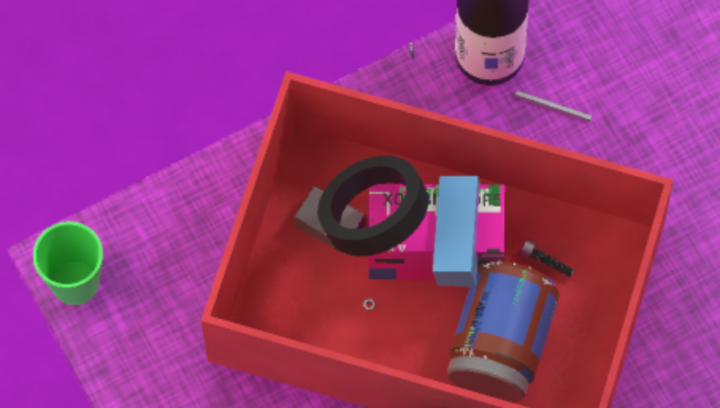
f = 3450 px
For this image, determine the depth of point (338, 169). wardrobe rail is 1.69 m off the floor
3.36 m
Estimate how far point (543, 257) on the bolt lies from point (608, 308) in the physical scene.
0.08 m
